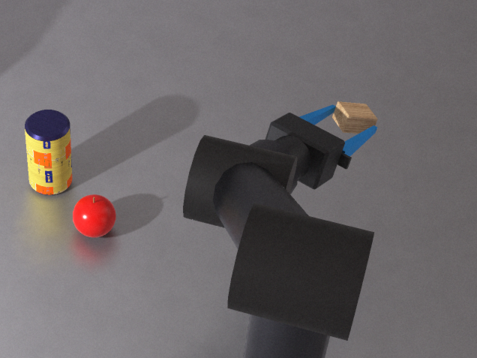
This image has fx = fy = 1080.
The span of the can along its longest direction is 0.13 m.
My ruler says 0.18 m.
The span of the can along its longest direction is 0.18 m.
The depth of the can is 2.15 m.
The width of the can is 0.09 m.
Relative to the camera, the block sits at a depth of 2.05 m.
